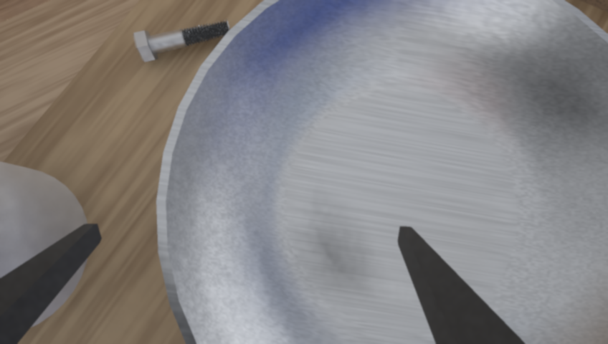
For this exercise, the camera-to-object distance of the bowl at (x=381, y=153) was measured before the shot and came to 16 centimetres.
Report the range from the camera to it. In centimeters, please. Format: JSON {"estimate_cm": 16}
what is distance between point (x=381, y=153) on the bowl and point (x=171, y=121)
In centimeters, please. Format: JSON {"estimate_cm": 9.9}
